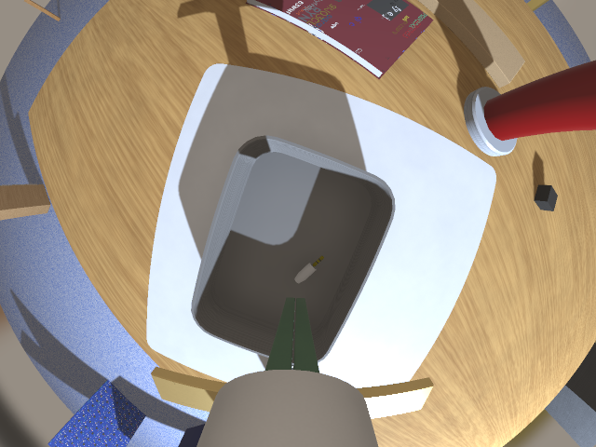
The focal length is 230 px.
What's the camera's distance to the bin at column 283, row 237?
23cm.
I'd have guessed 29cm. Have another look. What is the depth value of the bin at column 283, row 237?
23cm.
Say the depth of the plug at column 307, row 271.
23cm.
